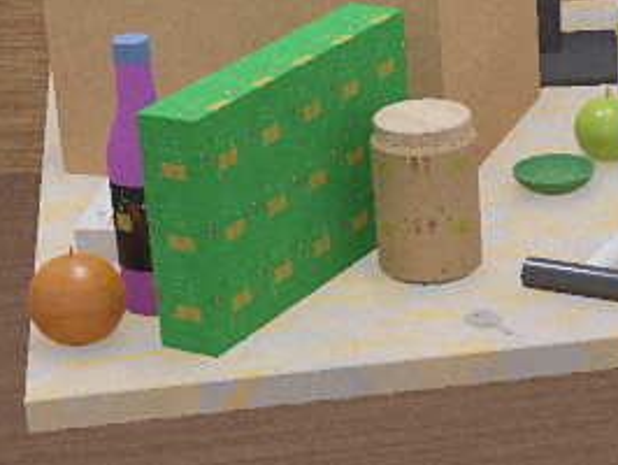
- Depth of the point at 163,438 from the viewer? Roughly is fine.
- About 3.7m
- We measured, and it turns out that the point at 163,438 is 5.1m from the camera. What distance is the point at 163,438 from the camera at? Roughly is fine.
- 5.1m
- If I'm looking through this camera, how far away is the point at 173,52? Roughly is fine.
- About 2.9m
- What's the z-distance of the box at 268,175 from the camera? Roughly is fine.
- About 2.4m
